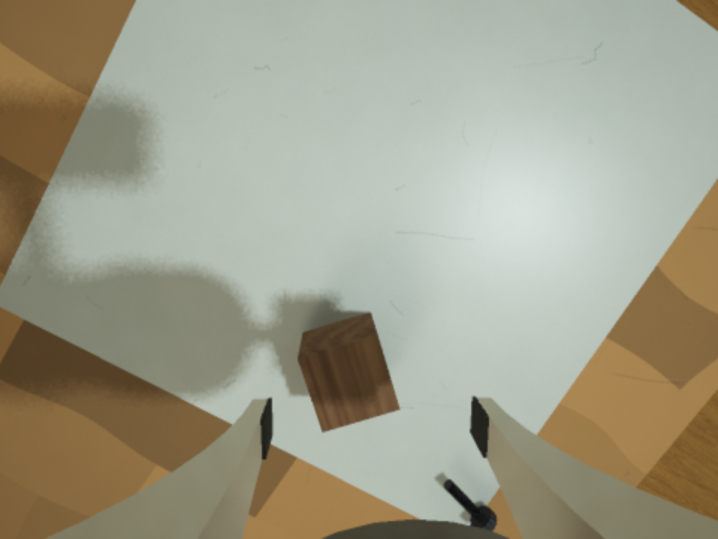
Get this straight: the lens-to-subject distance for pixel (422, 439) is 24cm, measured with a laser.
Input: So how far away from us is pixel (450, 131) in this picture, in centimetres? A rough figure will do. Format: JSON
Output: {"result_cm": 21}
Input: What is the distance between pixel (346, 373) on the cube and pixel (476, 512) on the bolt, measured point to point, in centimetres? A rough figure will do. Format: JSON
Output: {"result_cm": 12}
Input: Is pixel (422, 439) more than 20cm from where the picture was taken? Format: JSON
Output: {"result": true}
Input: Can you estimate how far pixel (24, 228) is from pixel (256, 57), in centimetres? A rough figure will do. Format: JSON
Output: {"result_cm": 13}
